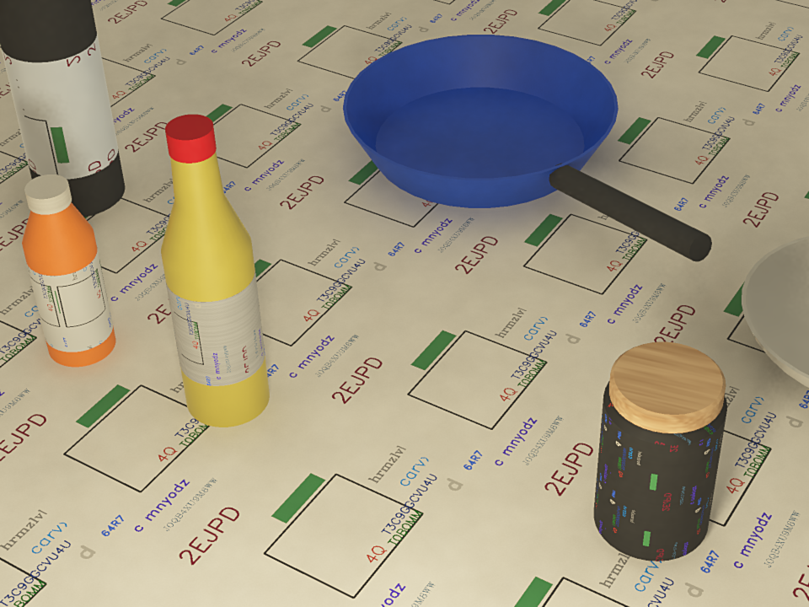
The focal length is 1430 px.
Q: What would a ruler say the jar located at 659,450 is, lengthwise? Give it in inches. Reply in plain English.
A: About 5.5 inches, I think.
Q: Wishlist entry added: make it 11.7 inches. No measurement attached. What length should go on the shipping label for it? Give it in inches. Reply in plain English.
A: Somewhere around 5.5 inches.
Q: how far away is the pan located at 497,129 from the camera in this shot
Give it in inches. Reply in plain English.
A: Depth: 50.9 inches.
